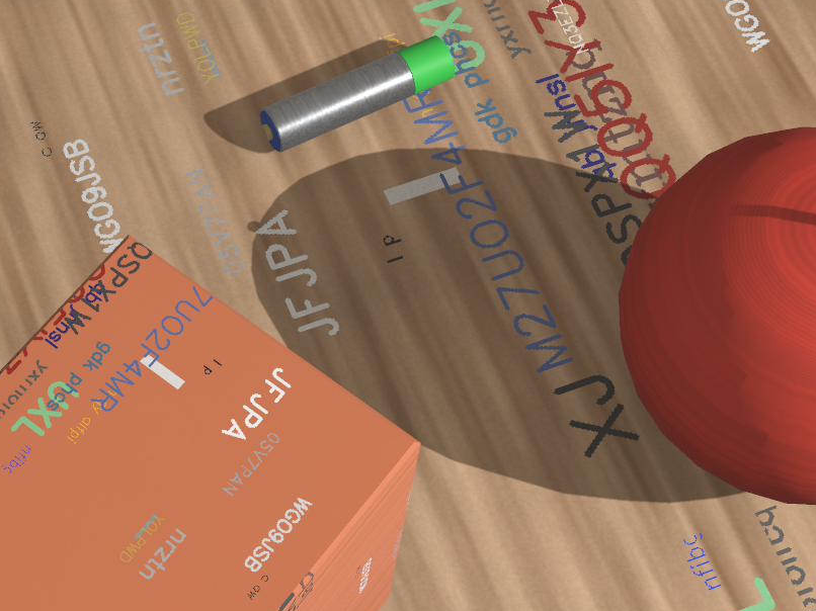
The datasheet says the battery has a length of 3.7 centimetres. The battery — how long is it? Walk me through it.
Real size = 3.7 cm (your figure)
There's nothing to calculate: the length is 3.7 cm.
